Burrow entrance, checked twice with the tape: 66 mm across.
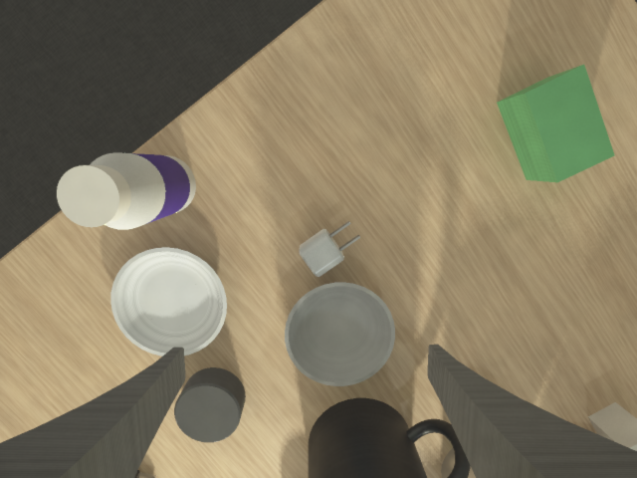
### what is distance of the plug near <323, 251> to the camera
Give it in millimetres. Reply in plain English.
The camera depth at the plug near <323, 251> is 286 mm.

